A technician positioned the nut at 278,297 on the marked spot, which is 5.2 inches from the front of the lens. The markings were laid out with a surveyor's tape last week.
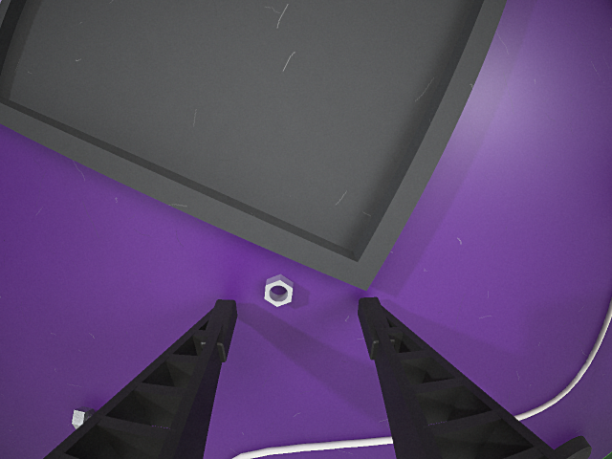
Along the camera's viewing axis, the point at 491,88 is 4.3 inches out.
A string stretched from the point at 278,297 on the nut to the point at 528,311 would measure 5.5 inches.
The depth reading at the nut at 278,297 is 5.2 inches.
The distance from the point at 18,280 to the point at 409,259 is 8.4 inches.
